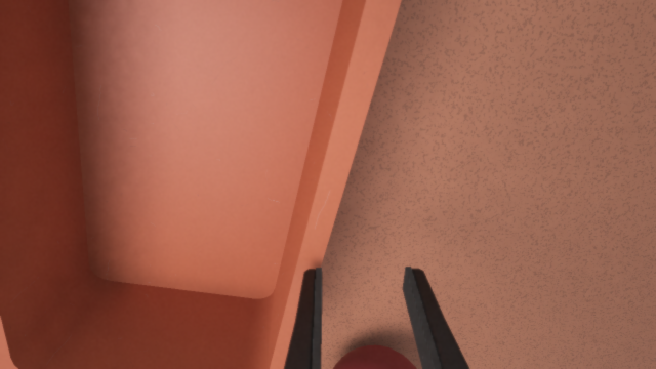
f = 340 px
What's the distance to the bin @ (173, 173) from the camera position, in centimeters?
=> 14.1 cm
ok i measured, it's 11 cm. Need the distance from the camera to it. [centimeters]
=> 11 cm
